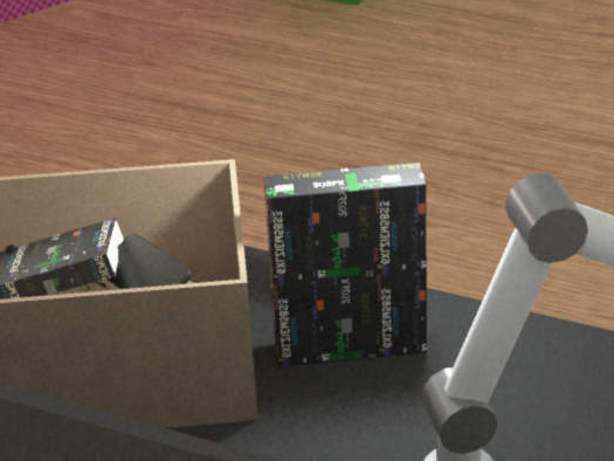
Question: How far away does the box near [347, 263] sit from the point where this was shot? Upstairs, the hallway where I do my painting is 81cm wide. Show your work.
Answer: Actual span ≈ 20.6 cm
Endpoints: (271, 270), (426, 259)
Span in the image = √((426 - 271)² + (270 - 259)²) = 155 px
Focal length ≈ 1720 px
Depth = focal length · actual span / span in the image = 1720 · 20.6 / 155 = 228.6 cm
